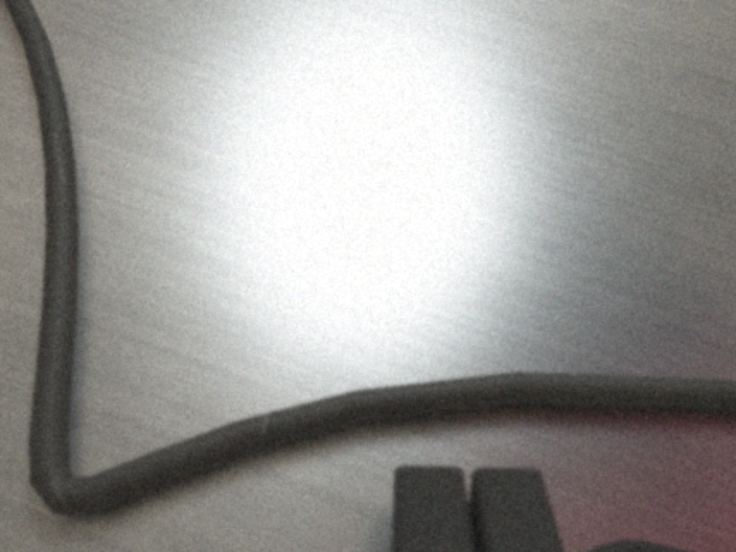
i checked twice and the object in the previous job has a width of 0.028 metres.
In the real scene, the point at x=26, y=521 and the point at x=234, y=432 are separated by 0.027 metres, point to point.
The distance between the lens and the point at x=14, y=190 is 0.106 metres.
